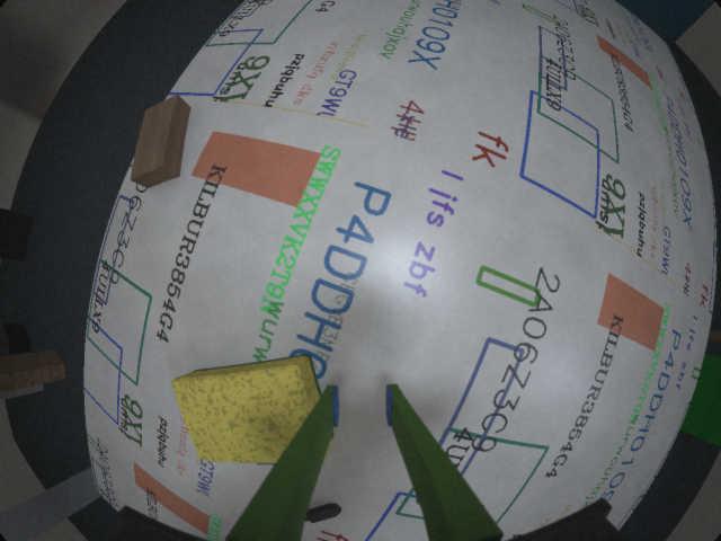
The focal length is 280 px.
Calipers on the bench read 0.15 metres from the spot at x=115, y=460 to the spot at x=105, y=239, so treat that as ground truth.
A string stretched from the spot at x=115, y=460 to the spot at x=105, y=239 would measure 0.15 metres.
